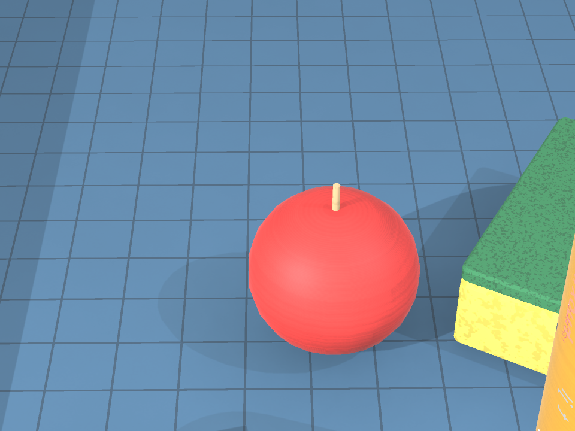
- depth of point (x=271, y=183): 52.6 centimetres.
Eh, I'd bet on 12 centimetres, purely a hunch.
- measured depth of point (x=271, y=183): 52.6 centimetres.
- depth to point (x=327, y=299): 41.2 centimetres.
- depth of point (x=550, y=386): 32.8 centimetres.
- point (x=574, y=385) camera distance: 31.2 centimetres.
